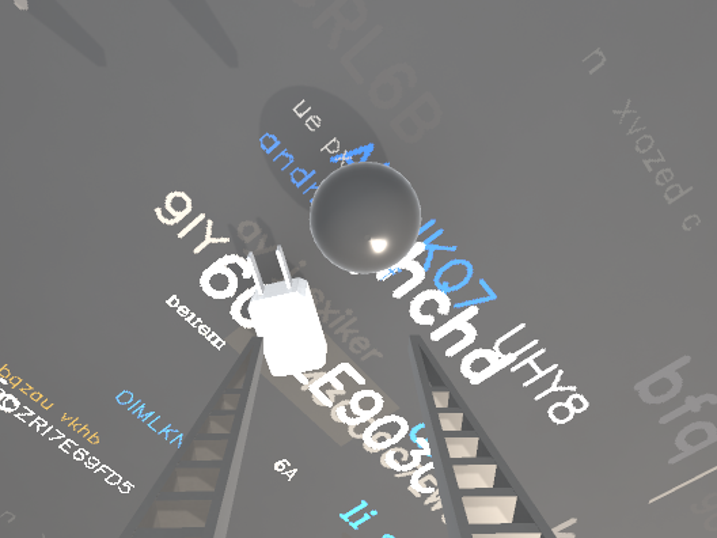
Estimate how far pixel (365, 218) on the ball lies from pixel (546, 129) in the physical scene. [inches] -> 3.5 inches
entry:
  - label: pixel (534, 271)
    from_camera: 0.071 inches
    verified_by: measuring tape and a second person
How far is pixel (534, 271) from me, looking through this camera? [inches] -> I think there's been a mix-up: it looks like 9.2 inches, not 0.071 inches.
